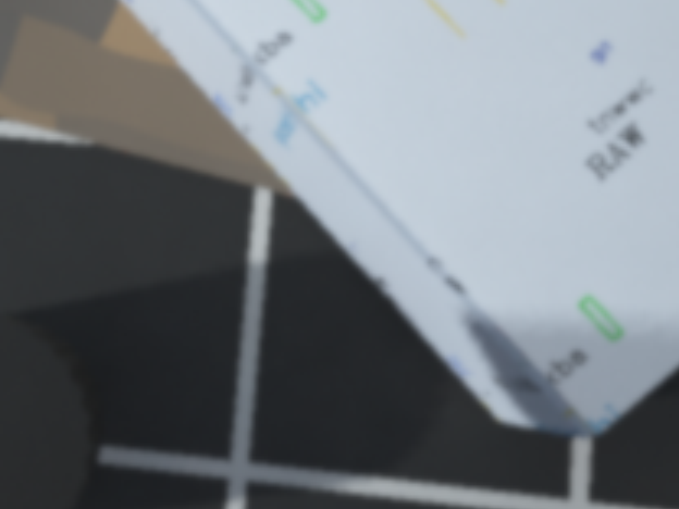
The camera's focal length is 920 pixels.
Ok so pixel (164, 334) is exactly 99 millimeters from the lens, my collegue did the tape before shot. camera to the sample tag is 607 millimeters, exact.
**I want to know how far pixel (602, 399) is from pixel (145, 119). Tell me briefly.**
53 millimeters

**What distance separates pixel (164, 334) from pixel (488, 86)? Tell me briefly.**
41 millimeters

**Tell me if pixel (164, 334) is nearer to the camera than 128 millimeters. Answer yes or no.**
Yes

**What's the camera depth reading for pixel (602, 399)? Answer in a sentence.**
That's 85 millimeters.

